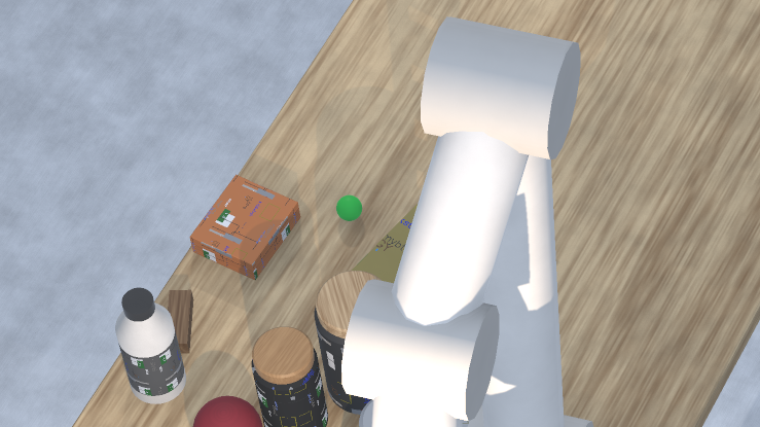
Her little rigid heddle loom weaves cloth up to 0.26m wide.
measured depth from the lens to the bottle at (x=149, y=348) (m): 3.16
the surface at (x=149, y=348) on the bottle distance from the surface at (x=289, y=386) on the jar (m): 0.15
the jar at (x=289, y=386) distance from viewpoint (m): 3.12
